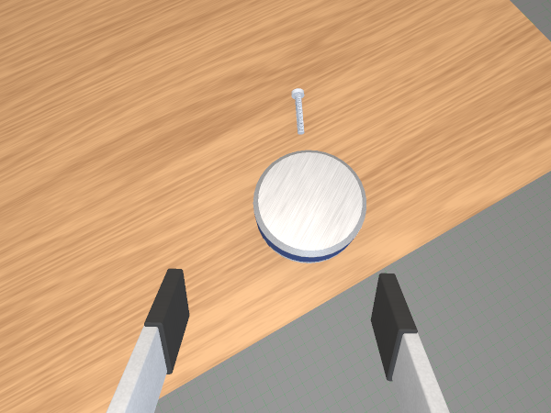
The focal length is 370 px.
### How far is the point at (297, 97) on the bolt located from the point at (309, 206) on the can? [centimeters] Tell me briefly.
Looks like 11.4 cm.

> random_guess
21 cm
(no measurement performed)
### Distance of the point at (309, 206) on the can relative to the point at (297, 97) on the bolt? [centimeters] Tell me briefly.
approx 11.4 cm

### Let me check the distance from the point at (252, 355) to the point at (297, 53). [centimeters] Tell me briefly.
84.5 cm or so.

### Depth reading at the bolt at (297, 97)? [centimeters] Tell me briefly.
Its depth is about 33.4 cm.

